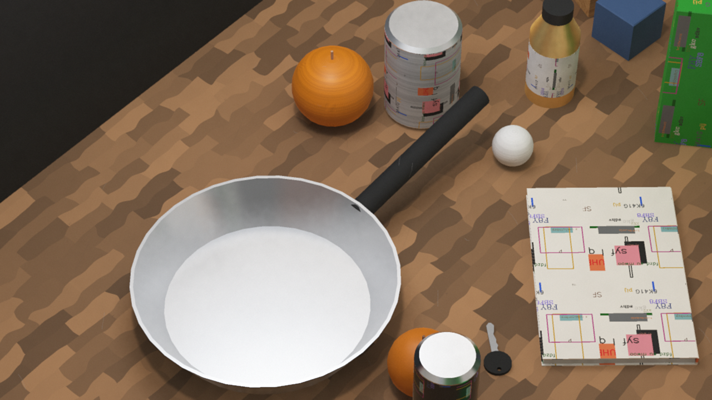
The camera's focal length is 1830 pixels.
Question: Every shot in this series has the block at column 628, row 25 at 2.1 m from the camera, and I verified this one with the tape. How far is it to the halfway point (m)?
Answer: It works out to 1.05 m.

